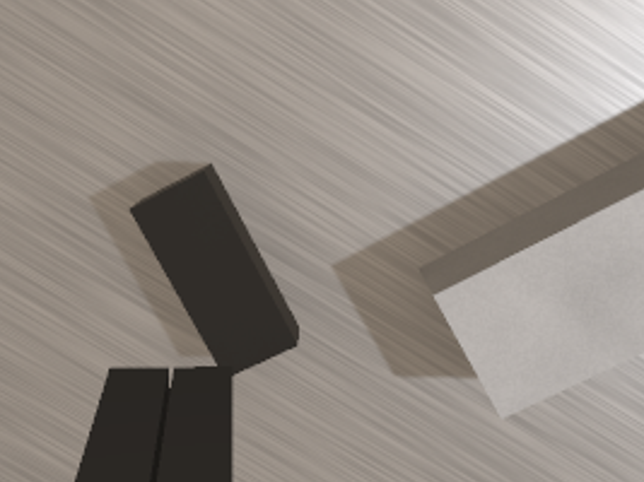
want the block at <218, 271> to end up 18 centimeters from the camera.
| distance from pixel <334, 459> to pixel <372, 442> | 1.2 centimeters |
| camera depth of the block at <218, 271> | 16.2 centimeters |
